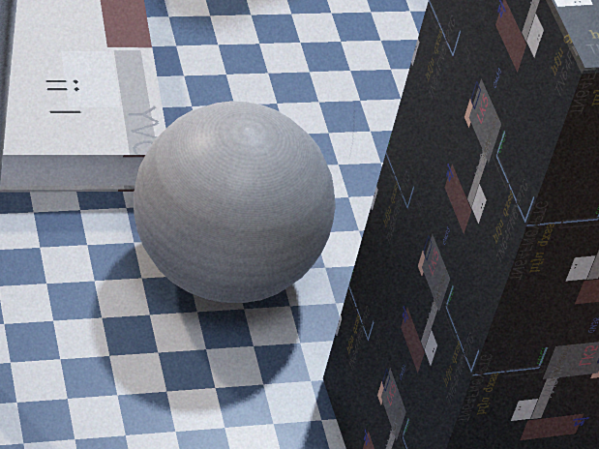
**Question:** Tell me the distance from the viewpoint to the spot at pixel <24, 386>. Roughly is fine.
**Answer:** 58cm

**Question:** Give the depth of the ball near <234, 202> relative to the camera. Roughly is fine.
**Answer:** 57cm

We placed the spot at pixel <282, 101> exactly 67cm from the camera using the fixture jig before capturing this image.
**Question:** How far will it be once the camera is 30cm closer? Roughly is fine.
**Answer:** 37cm

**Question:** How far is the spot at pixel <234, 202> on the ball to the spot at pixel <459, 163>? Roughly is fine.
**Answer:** 10cm

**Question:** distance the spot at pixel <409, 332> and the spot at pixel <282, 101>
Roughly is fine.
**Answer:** 16cm

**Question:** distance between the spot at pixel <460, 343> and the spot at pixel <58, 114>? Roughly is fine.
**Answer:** 18cm

